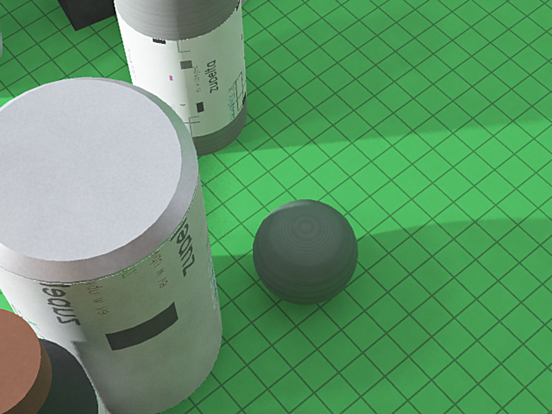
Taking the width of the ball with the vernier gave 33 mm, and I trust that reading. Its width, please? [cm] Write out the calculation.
Physical size ≈ 3.3 cm, as given
So the width is 3.3 cm.
